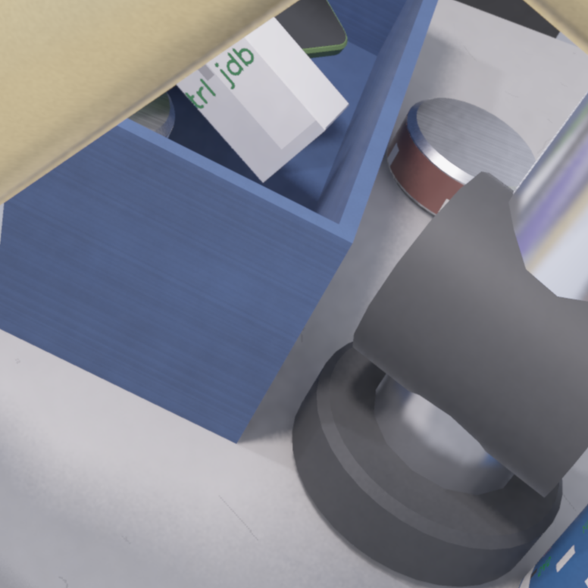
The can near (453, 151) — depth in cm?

76.8

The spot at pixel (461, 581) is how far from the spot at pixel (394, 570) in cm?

2.9

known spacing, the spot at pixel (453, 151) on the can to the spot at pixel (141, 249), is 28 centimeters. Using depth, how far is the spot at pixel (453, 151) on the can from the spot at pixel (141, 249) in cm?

28

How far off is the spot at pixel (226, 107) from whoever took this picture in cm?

65.3

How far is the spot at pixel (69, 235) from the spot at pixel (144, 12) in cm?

28.5

